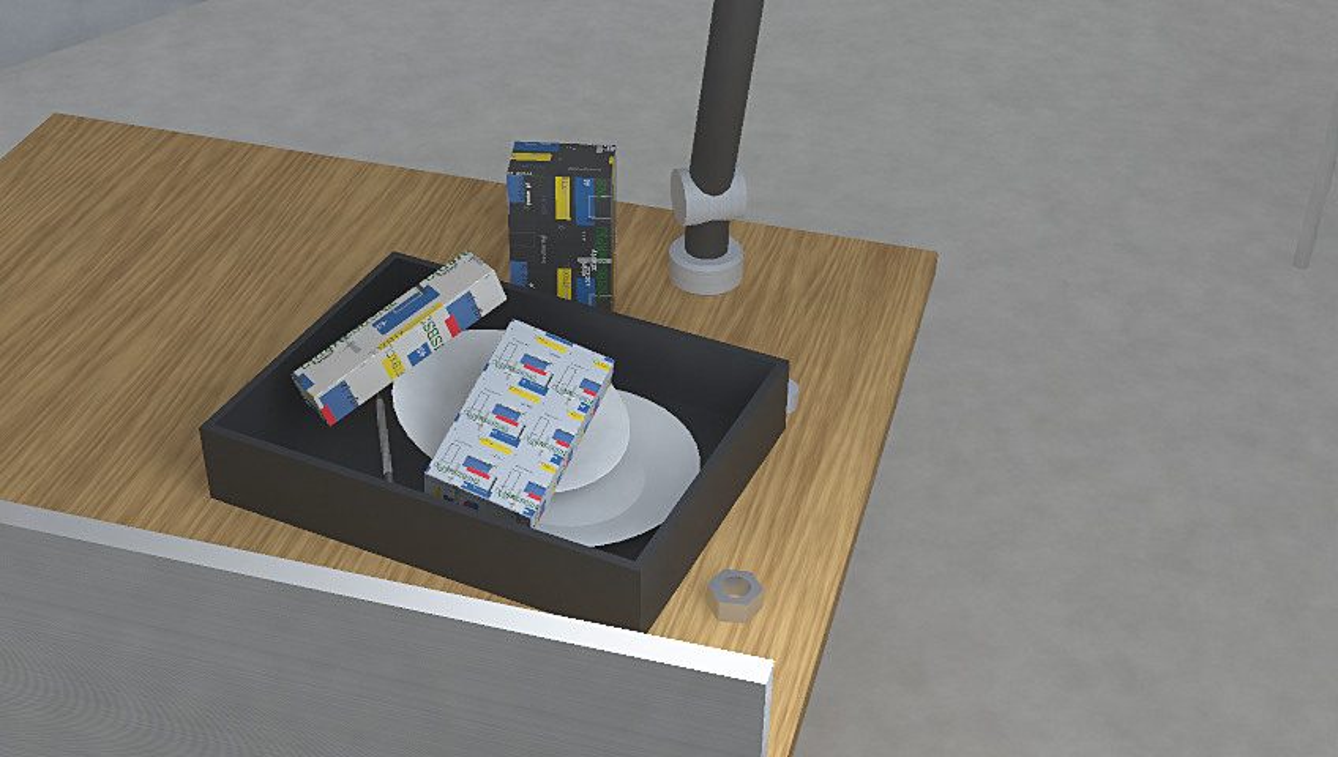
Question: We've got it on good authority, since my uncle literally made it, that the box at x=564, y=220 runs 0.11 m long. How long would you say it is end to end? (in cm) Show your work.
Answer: Actual span ≈ 11.0 cm (given)
So the length is 11.0 cm.
